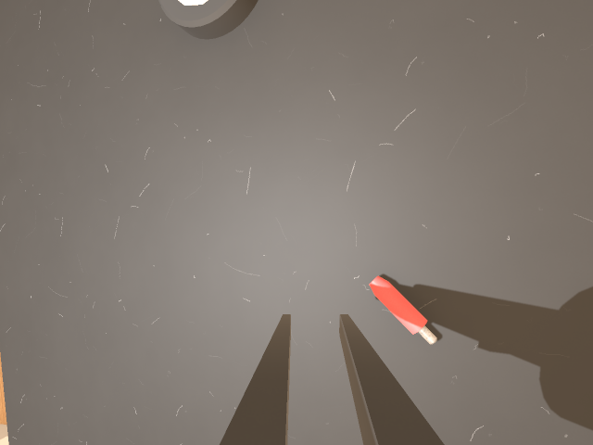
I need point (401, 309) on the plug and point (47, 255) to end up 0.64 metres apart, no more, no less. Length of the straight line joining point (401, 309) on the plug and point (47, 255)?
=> 0.351 metres.
